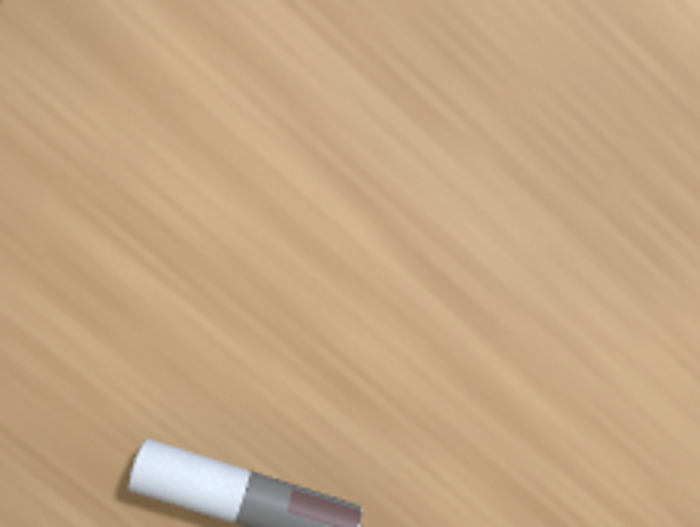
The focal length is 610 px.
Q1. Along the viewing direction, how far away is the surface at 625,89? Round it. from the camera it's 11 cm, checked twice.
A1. That's given as 11 cm.

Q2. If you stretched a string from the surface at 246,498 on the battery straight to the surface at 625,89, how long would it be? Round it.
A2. I get 9 cm.

